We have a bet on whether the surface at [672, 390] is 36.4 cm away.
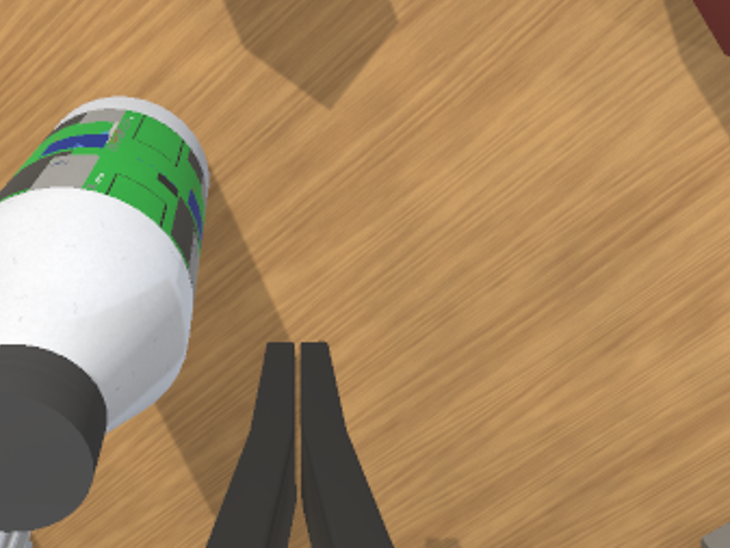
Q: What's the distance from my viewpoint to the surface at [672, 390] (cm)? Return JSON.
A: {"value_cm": 30.7}
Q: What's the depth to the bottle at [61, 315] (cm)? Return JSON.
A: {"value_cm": 12.4}
